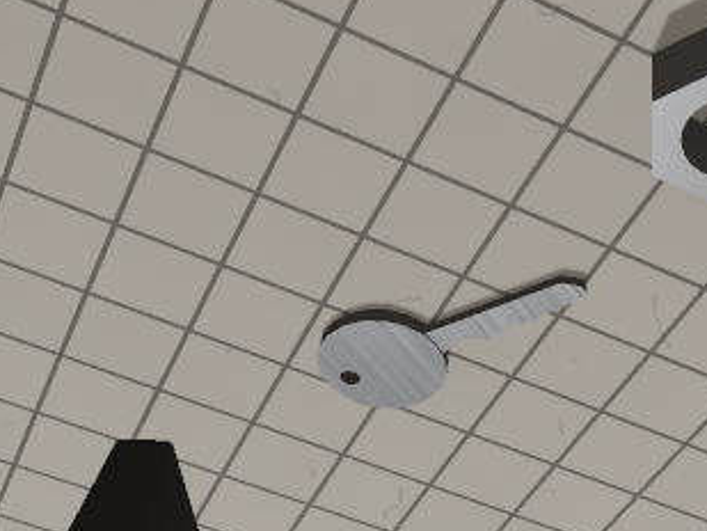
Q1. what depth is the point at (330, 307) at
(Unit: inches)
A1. 10.4

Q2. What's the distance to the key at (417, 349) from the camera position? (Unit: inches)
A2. 10.4

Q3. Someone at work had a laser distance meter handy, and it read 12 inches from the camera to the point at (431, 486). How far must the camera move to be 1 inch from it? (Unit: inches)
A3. 11

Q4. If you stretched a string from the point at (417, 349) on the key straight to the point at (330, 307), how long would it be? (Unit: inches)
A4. 0.7

